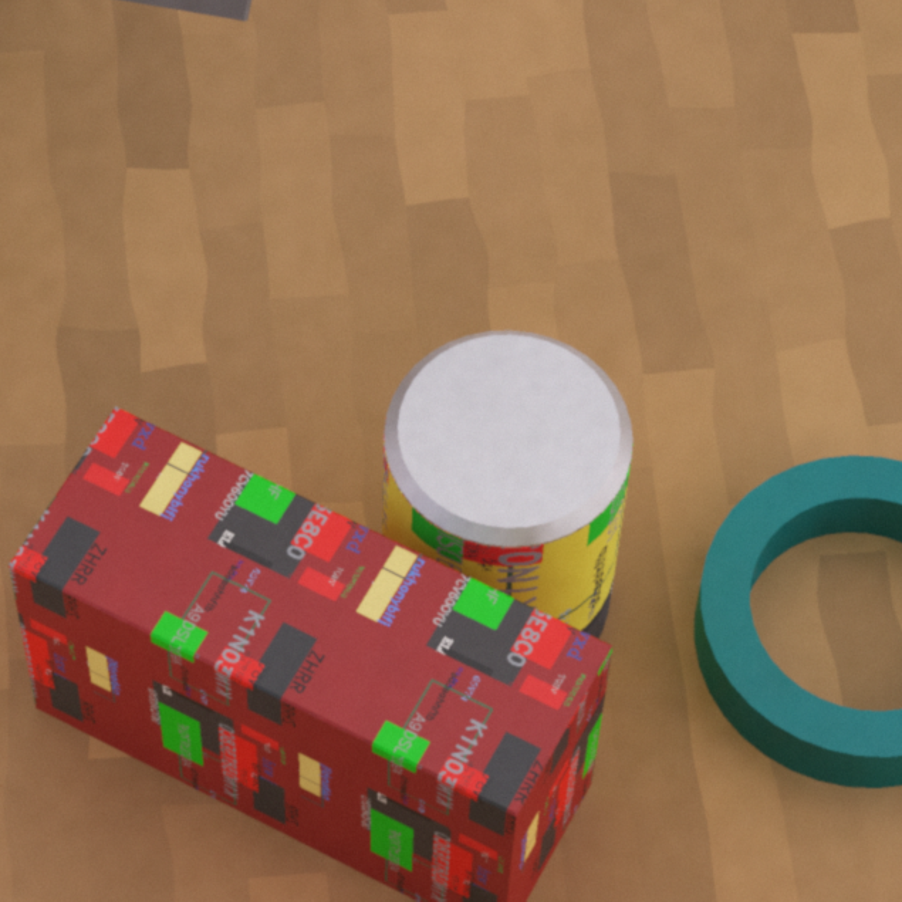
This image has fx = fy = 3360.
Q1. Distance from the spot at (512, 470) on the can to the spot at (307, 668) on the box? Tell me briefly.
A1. 85 mm or so.

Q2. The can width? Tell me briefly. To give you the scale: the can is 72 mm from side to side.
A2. According to the information above, 72 mm.

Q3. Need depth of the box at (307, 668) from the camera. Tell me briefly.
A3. Depth: 965 mm.

